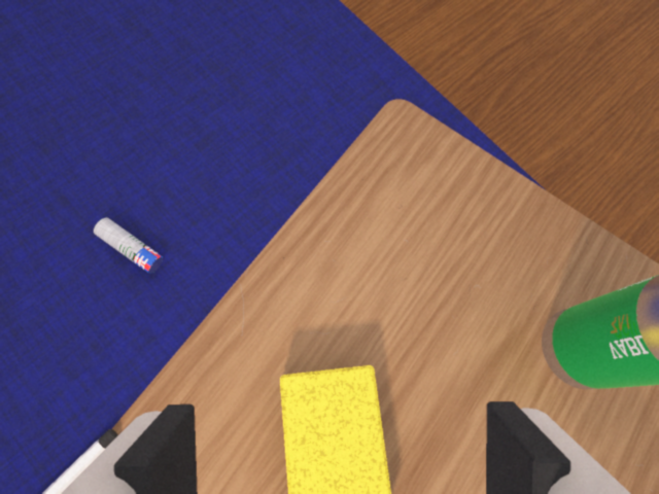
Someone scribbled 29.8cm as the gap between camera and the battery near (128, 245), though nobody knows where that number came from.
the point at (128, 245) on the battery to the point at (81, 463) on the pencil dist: 13.9cm
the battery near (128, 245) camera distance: 32.9cm
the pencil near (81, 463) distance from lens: 28.8cm
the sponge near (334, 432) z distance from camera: 28.3cm
